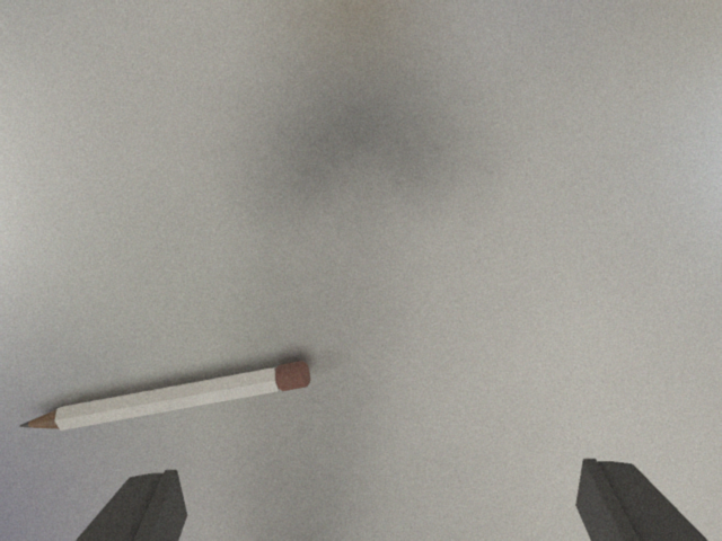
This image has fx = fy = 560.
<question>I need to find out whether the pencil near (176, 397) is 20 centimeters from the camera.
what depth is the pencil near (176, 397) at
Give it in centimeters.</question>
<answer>~17 centimeters</answer>
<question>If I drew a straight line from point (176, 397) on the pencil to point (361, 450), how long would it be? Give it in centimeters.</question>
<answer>~6 centimeters</answer>
